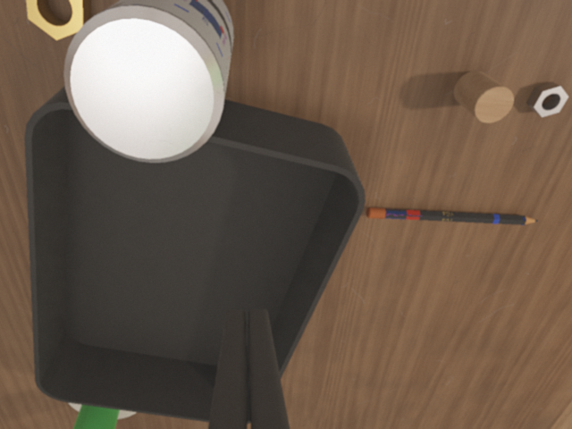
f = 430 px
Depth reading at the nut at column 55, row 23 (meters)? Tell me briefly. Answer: It's 0.252 metres away.
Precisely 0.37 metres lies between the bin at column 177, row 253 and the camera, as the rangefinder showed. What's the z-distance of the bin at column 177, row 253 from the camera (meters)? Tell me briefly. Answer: The depth is 0.37 metres.
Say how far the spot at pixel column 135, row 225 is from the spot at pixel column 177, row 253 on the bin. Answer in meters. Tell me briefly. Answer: It comes to 0.044 metres.
